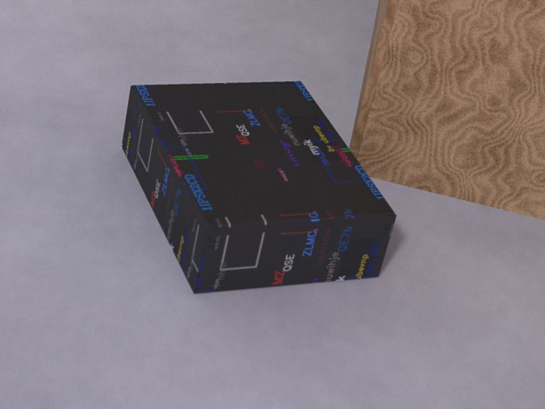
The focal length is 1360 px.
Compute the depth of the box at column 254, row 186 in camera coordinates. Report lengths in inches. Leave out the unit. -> 18.6
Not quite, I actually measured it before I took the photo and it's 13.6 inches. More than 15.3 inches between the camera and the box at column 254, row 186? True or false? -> False
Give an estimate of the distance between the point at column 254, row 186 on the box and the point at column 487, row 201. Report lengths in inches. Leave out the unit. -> 3.4
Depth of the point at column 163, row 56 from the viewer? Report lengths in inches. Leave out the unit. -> 17.2
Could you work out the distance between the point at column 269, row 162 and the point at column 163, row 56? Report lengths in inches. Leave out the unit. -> 3.7
